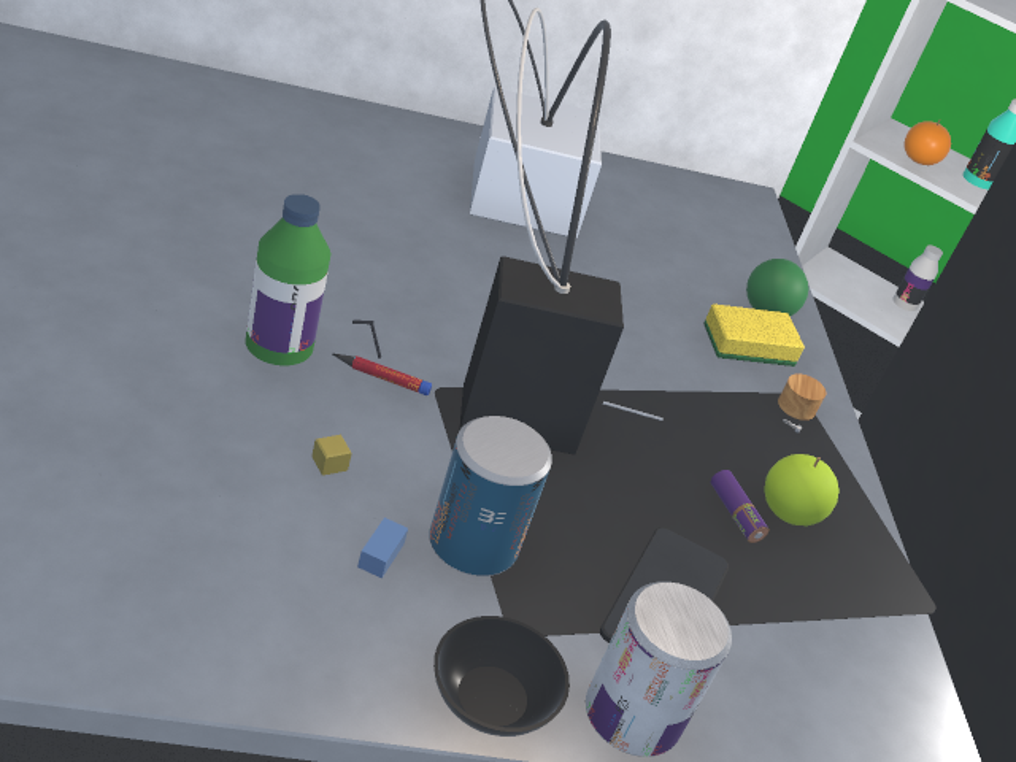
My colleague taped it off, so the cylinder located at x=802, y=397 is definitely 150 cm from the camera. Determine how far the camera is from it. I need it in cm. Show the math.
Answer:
Depth = 150.0 cm, as given
So the depth is 150.0 cm.
